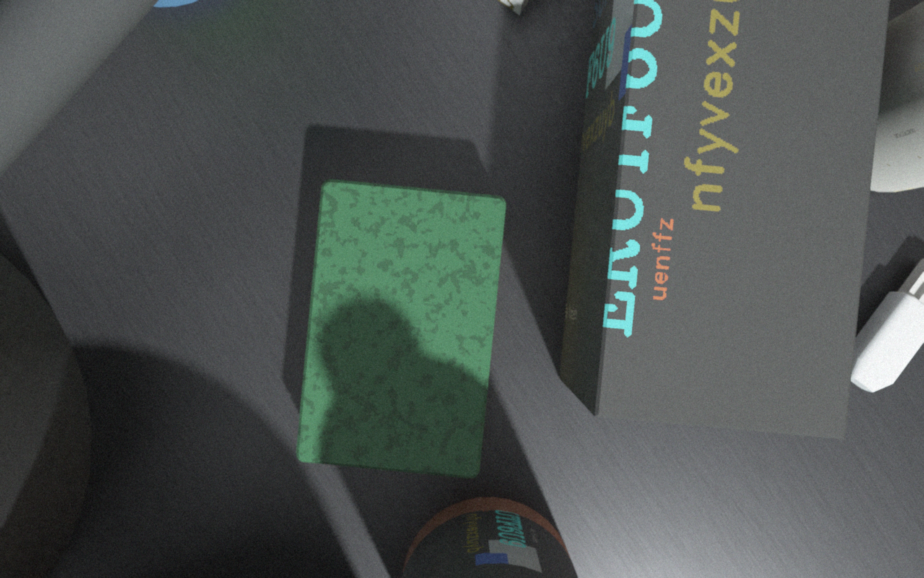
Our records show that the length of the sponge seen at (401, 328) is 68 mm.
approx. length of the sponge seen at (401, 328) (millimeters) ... 68
